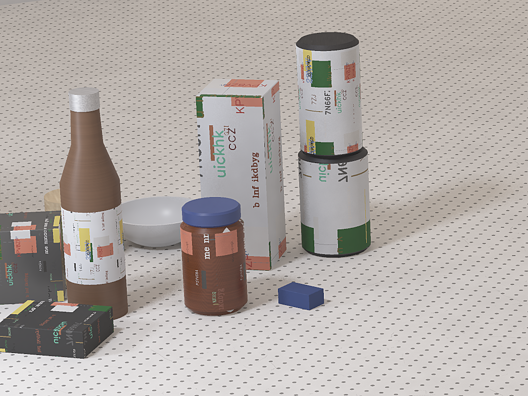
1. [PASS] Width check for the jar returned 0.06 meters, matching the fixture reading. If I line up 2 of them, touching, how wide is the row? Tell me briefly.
That would be 0.12 meters.
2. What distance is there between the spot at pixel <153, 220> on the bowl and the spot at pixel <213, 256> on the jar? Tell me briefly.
0.29 meters
